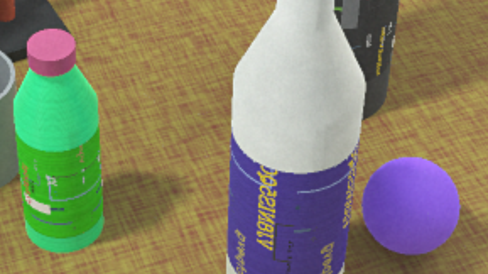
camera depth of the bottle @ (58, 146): 0.872m
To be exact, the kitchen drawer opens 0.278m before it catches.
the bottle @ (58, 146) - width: 0.052m
